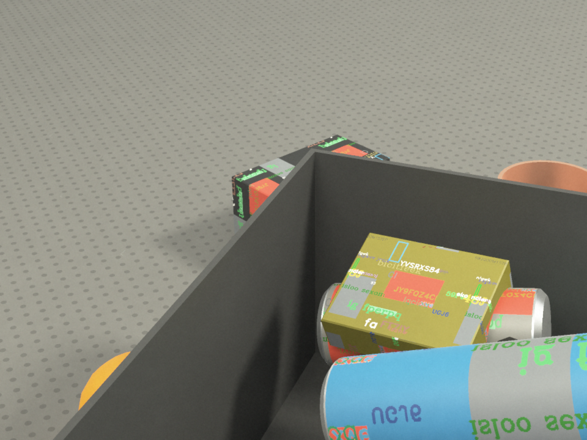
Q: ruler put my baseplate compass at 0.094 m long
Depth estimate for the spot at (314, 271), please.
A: 0.698 m
